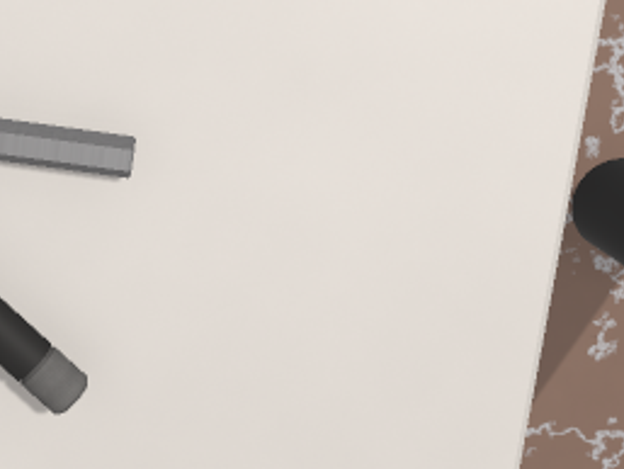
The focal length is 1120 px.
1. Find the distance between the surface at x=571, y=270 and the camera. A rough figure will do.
1.13 metres
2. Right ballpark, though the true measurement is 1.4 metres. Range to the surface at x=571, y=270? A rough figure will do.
1.4 metres
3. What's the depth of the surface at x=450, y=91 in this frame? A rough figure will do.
0.29 metres
